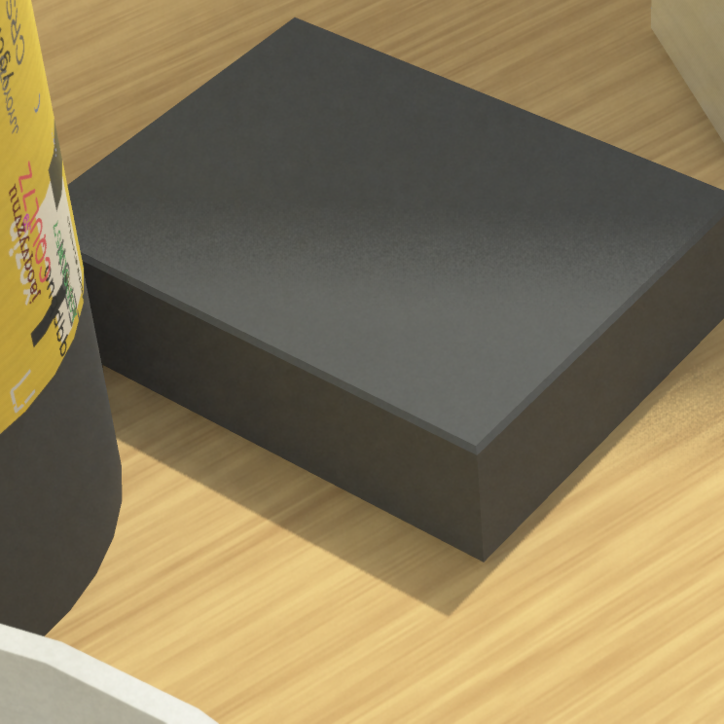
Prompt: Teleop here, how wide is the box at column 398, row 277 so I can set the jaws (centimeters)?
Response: 9.5cm

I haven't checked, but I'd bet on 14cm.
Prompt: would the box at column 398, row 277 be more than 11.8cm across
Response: nope

